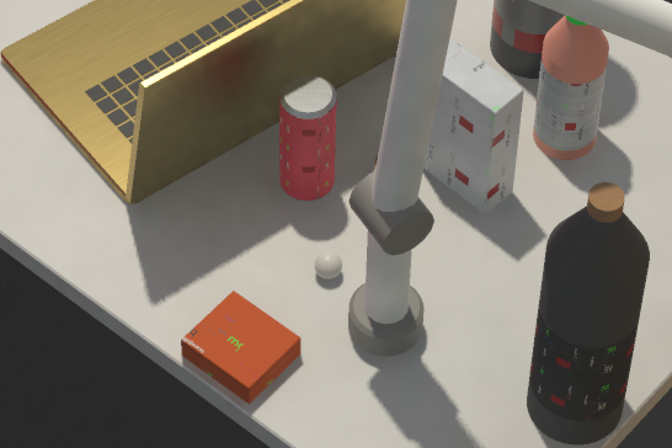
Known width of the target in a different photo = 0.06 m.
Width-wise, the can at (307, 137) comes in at 0.05 m.
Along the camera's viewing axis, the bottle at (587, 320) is 2.28 m out.
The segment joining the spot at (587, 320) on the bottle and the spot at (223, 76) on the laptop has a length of 0.43 m.
